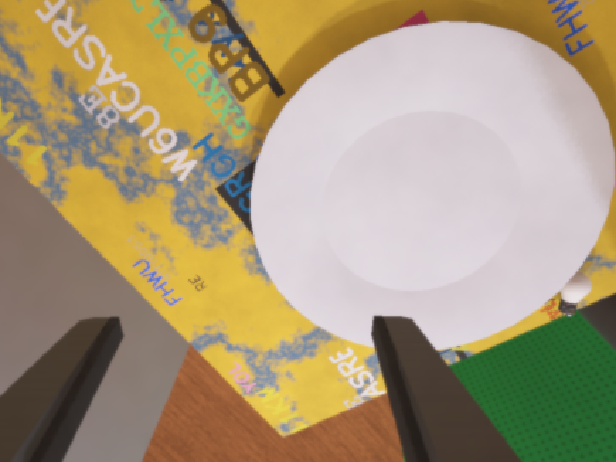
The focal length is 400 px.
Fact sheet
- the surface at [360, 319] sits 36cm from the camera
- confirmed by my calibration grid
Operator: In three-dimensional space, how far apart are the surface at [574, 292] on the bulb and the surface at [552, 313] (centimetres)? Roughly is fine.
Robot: I get 4cm.
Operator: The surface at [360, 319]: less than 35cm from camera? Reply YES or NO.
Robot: NO
